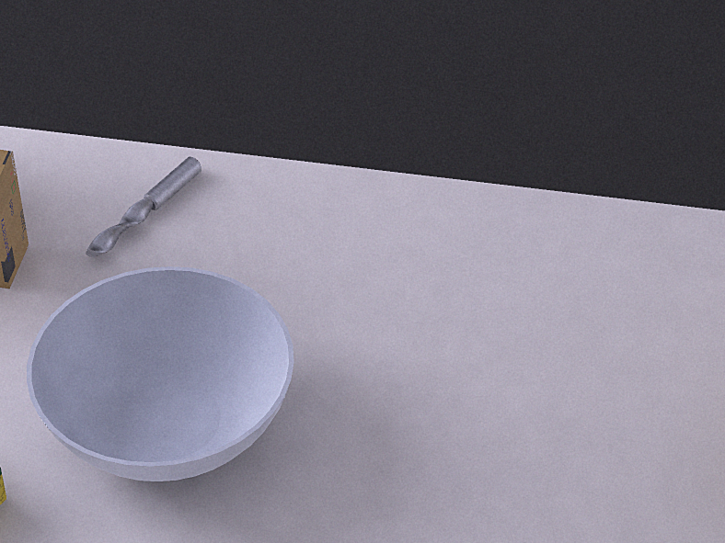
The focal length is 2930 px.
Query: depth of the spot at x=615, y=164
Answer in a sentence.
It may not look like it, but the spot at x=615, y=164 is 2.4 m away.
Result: The stated value is 2.4 m.
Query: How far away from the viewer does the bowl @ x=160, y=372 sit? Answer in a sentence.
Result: The depth is 1.82 m.
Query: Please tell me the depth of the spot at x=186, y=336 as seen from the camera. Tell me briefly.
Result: 1.83 m from the camera.
